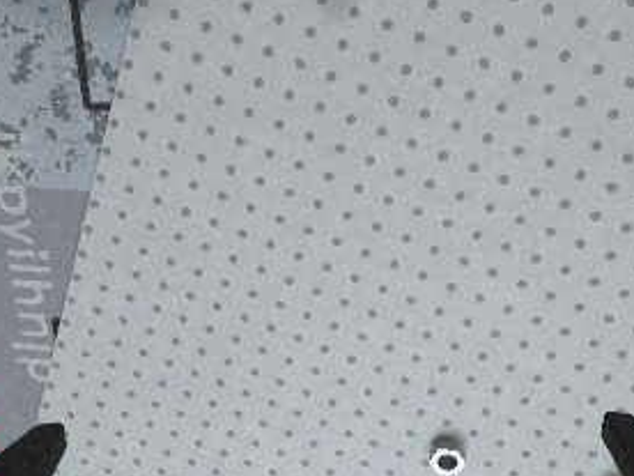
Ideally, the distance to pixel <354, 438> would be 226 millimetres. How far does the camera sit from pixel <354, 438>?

Around 247 millimetres

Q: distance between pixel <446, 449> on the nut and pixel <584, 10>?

Around 134 millimetres

